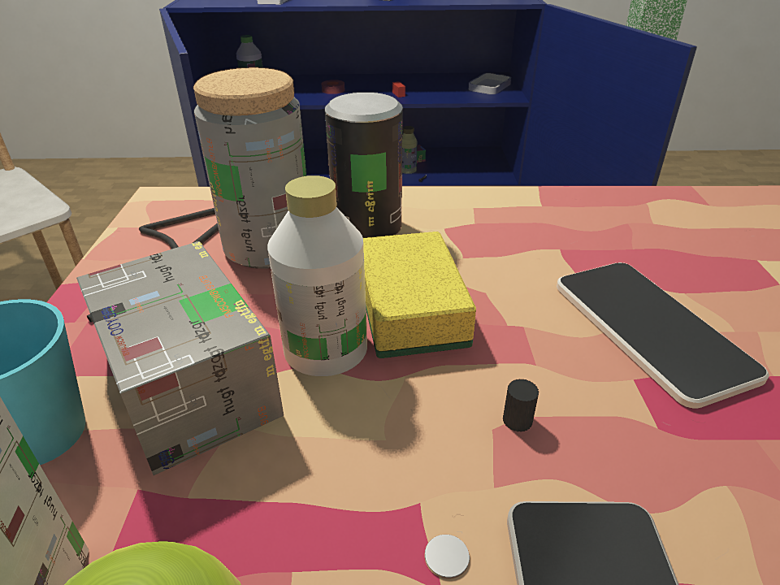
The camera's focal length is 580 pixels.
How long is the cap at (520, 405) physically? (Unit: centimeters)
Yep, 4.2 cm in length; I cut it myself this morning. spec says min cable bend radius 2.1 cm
4.2 cm.
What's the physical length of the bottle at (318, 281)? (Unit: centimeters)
Approx. 17.8 cm.
